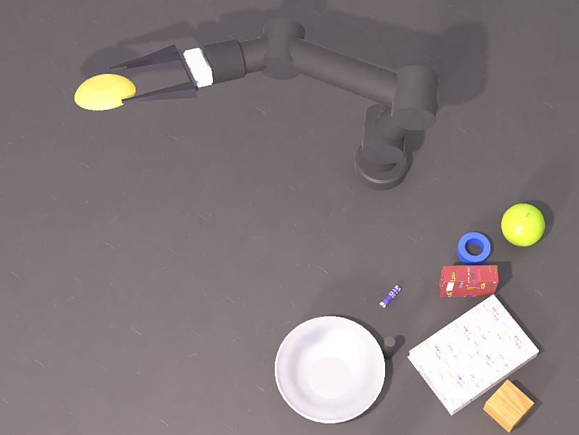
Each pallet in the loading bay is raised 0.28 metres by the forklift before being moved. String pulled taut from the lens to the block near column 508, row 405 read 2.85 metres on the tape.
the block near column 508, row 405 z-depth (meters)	2.85
